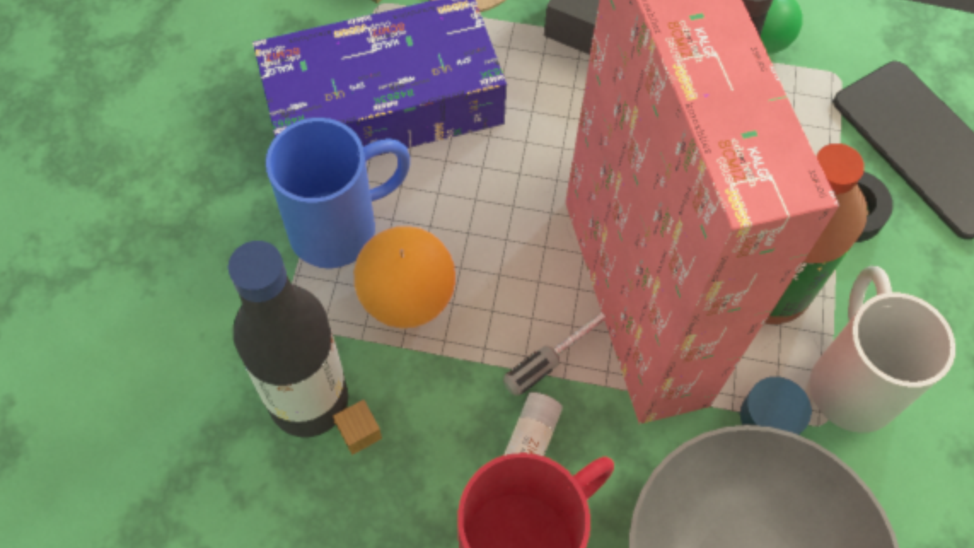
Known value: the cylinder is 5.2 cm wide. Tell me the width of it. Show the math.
True size = 5.2 cm, as given
So the width is 5.2 cm.
